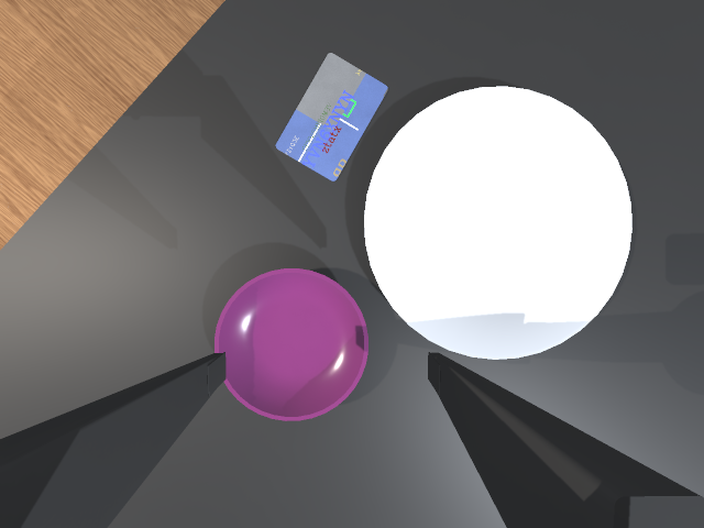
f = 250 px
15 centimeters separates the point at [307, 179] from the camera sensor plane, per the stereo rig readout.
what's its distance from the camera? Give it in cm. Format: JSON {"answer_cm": 15}
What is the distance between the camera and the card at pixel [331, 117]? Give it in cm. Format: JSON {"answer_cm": 14.9}
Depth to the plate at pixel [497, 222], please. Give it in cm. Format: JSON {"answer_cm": 15}
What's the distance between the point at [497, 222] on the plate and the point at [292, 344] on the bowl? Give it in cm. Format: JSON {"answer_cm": 14.3}
